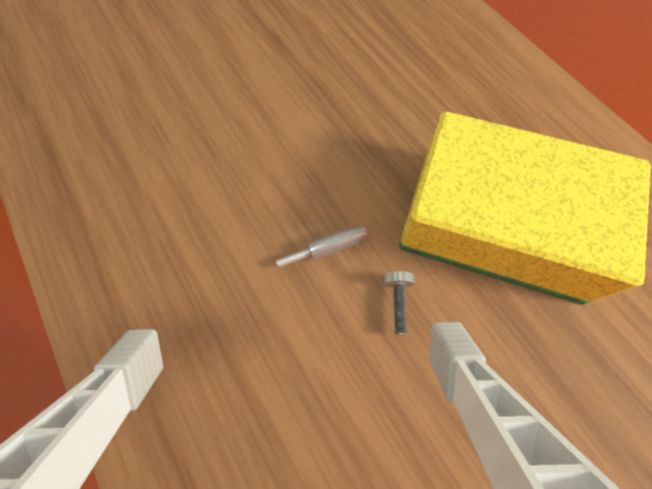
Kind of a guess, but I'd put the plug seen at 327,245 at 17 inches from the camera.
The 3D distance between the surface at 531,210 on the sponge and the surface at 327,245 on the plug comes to 4 inches.
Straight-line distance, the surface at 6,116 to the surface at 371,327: 10 inches.
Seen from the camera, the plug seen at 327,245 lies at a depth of 7 inches.
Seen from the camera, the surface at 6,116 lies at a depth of 9 inches.
